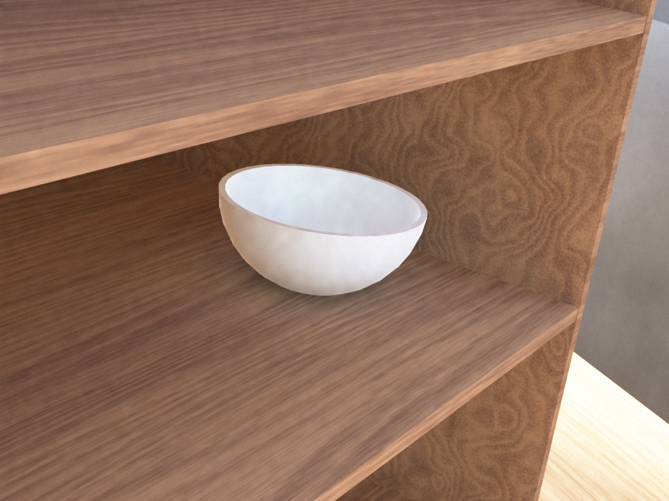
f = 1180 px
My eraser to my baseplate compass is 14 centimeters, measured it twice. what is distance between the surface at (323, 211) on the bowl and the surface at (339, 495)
21 centimeters.

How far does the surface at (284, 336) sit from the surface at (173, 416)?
8.3 centimeters.

